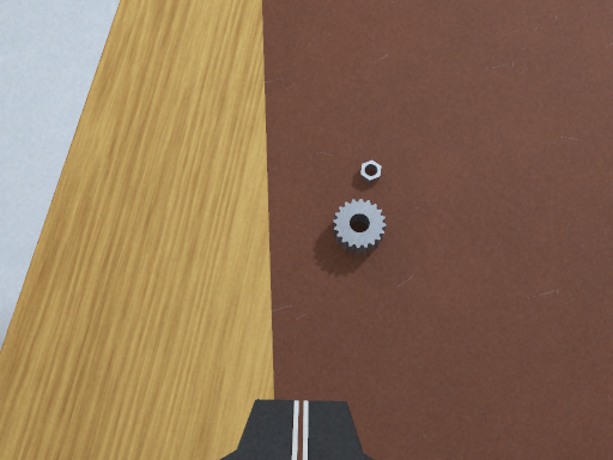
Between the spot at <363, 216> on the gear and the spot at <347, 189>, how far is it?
1 in.
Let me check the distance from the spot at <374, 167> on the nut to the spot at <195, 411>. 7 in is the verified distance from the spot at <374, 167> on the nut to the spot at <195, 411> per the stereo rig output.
7 in.
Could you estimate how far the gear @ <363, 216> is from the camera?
13 in.
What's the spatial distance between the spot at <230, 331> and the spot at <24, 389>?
5 in.
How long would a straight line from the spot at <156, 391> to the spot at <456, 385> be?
7 in.
